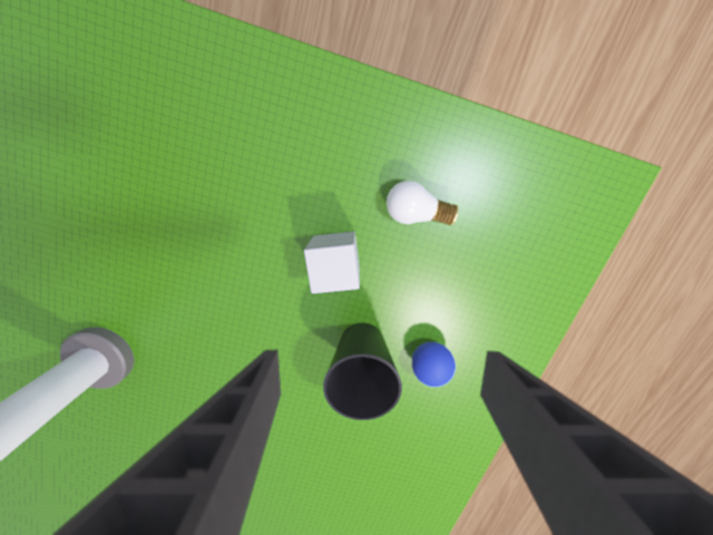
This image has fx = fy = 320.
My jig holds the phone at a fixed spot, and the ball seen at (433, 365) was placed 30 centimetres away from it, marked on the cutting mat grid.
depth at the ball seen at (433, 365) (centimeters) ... 30
